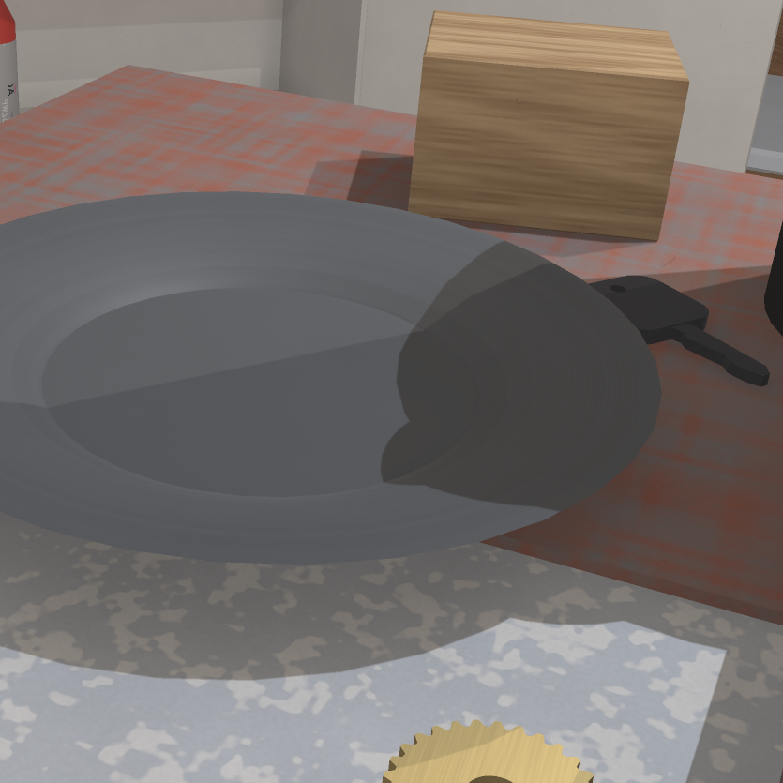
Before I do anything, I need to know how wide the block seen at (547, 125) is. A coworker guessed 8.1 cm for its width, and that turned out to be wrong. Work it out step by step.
Depth ≈ 34.2 cm
Opposite edges: (418, 111), (678, 138)
Apparent size = √((678 − 418)² + (138 − 111)²) = 261 px
Focal length ≈ 1330 px
Real size = depth × apparent size ÷ focal length = 34.2 × 261 ÷ 1330 = 6.7 cm
